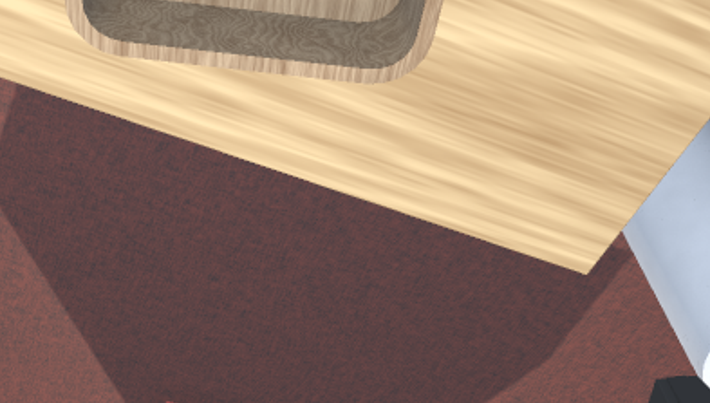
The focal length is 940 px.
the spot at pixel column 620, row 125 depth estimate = 47.2 cm
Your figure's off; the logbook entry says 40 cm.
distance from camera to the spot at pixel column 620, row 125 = 40 cm
